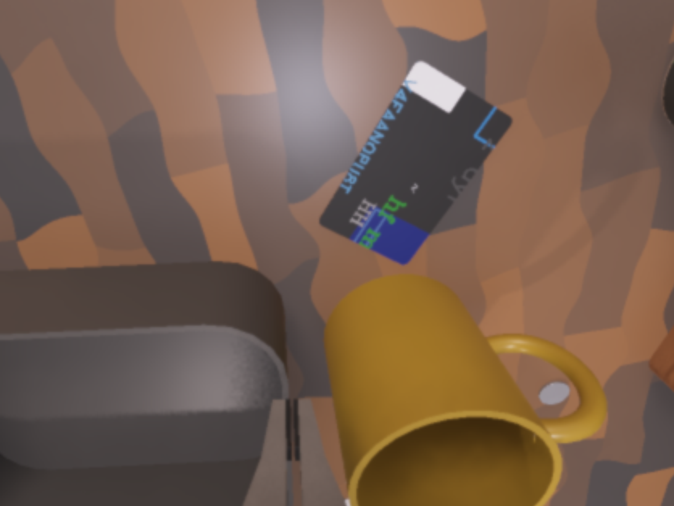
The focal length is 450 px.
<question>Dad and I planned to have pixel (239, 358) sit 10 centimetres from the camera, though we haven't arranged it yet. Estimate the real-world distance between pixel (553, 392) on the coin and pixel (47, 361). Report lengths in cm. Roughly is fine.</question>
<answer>Around 30 centimetres.</answer>
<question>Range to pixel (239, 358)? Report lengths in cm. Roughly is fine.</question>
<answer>Looks like 25 centimetres.</answer>
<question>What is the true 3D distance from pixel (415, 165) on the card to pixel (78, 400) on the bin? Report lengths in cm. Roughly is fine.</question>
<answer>Approximately 23 centimetres.</answer>
